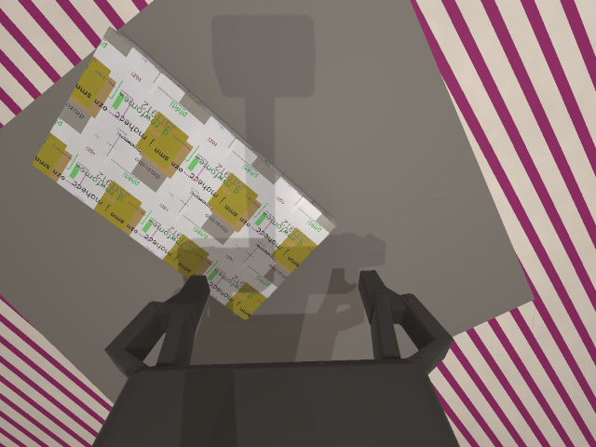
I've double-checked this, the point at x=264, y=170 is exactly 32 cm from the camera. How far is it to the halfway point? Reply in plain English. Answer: That comes to 16 cm.
